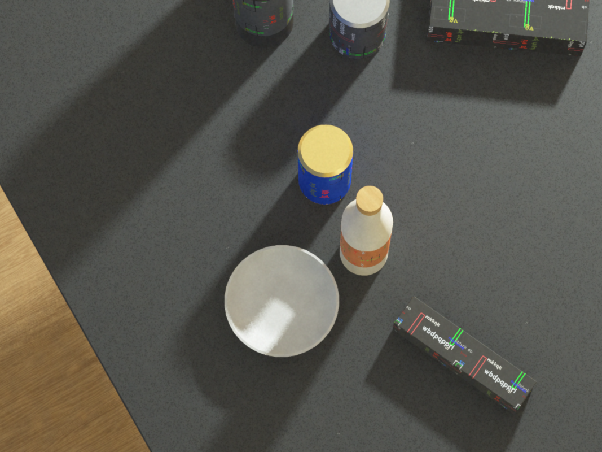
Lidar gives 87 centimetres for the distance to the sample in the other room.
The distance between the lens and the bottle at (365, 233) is 197 centimetres.
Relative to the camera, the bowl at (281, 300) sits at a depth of 211 centimetres.
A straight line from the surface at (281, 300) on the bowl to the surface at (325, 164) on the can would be 19 centimetres long.
